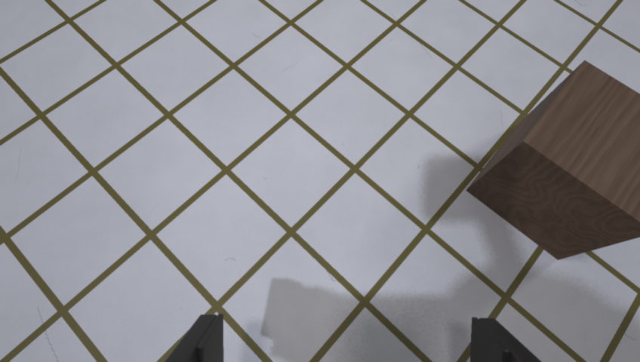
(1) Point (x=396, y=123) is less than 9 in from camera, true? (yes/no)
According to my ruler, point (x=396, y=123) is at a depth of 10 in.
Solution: No
